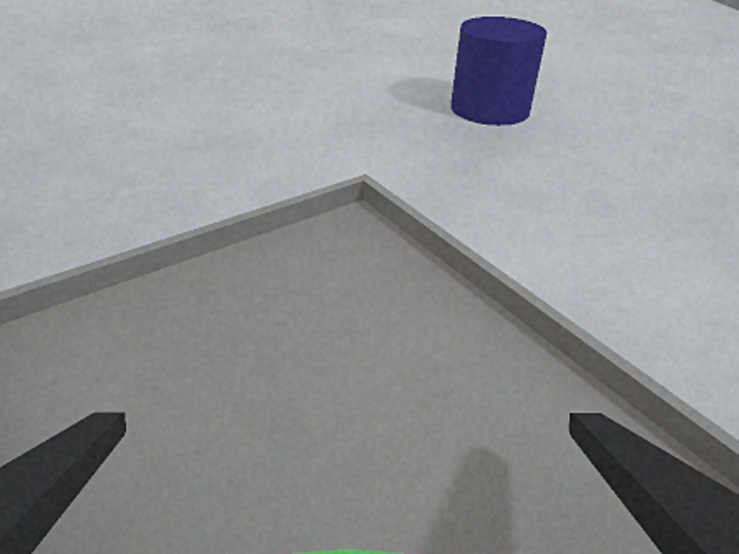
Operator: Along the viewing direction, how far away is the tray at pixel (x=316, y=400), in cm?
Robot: About 17.2 cm.
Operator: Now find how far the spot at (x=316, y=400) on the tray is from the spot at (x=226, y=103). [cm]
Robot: About 22.4 cm.
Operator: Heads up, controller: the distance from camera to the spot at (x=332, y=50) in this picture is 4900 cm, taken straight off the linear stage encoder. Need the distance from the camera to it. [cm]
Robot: About 41.5 cm, going by the photo. Is 4900 cm a typo?
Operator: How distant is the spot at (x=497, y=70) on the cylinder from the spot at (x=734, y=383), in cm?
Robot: About 19 cm.
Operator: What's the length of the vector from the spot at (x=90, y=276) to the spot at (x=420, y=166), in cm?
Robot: About 15.7 cm.
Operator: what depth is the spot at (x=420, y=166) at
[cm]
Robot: About 28.9 cm.
